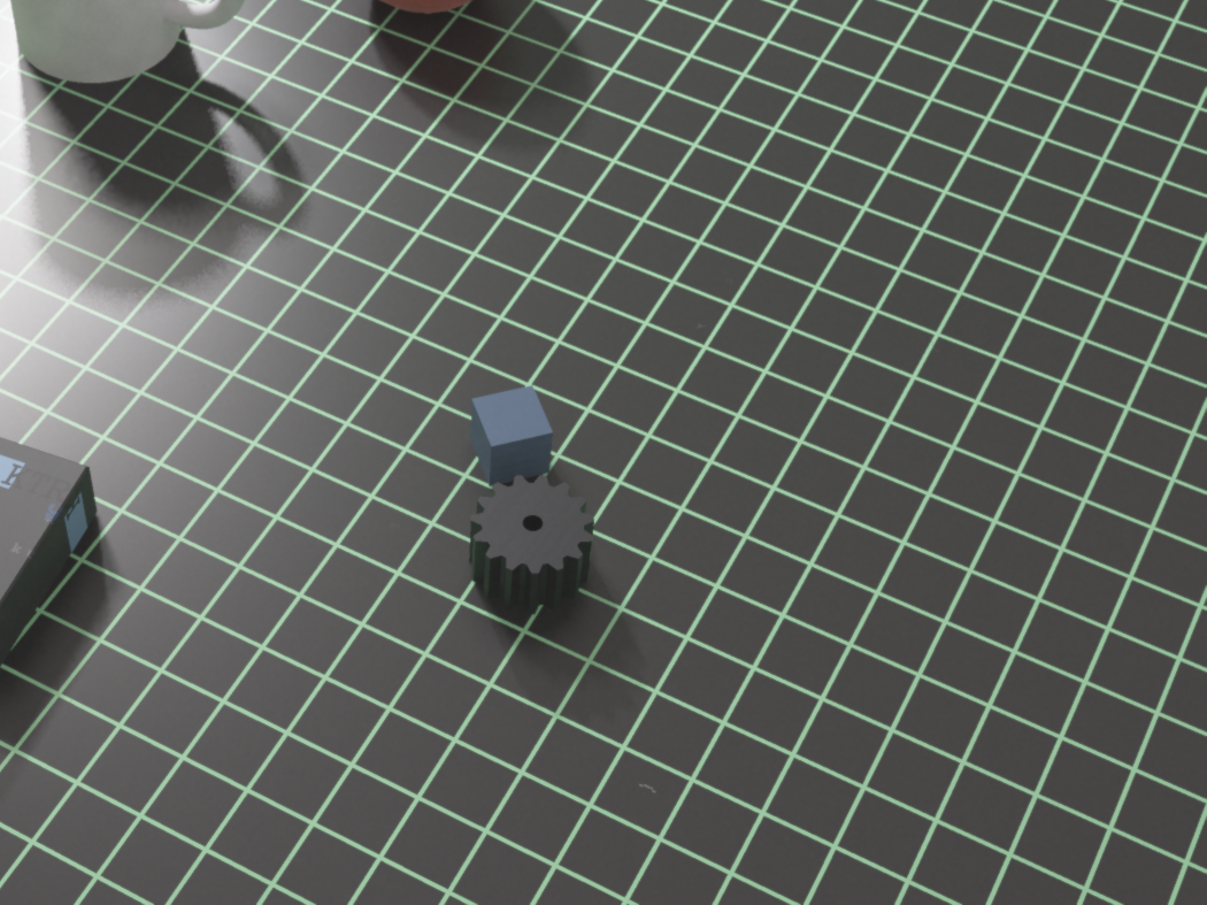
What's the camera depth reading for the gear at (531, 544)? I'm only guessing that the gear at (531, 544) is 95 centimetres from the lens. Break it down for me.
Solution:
True span: about 4.0 cm
Opposite edges: (470, 540), (591, 548)
Span in pixels = sqrt((591 - 470)^2 + (548 - 540)^2) = 121 px
Focal length: about 2180 px
Depth = focal length * true span / span in pixels = 2180 * 4.0 / 121 = 72.1 cm
